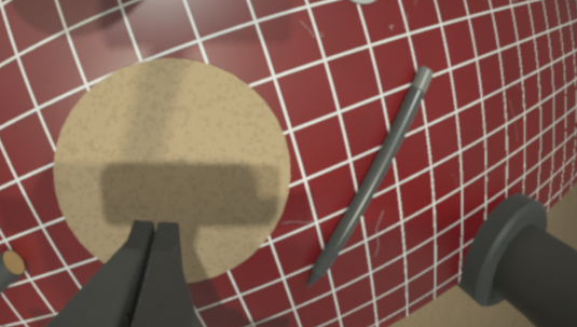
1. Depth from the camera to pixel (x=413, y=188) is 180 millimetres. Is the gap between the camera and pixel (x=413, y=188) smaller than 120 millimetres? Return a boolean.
False
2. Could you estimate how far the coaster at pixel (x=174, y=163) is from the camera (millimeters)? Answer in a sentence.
It's 131 millimetres away.
